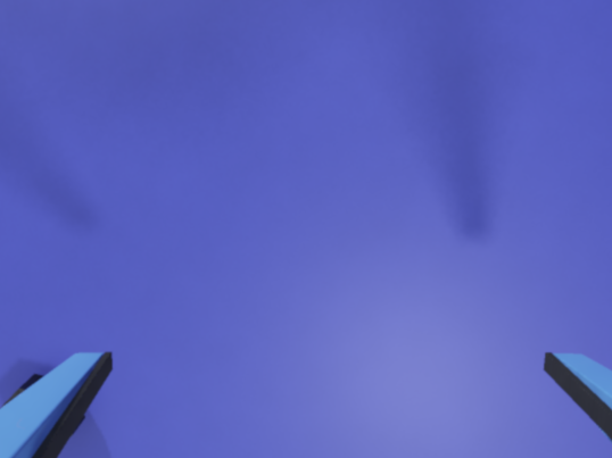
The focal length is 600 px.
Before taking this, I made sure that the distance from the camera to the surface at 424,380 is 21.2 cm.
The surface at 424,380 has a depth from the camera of 21.2 cm.
